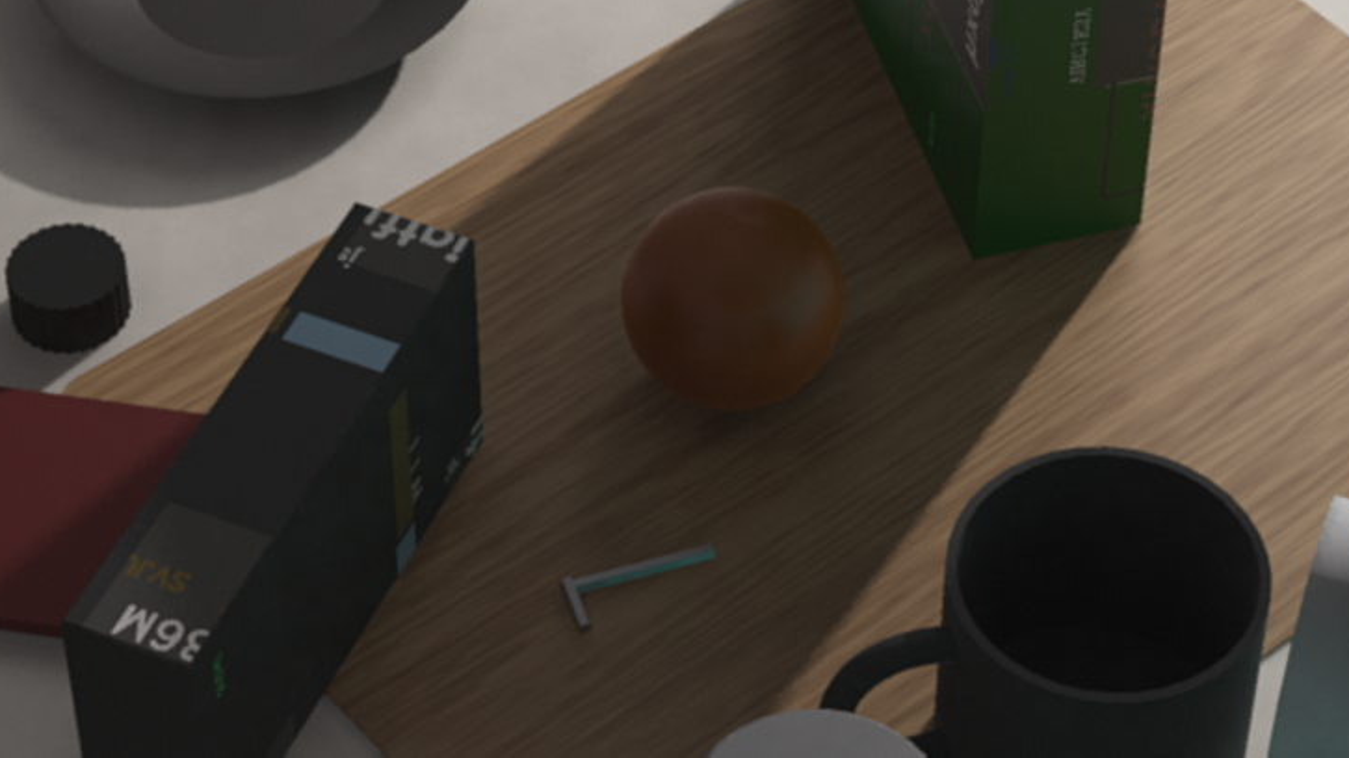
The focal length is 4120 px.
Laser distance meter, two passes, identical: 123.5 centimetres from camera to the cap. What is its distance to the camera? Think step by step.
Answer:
Distance from the camera ≈ 123.5 cm, as given
There's nothing to calculate: the depth is 123.5 cm.
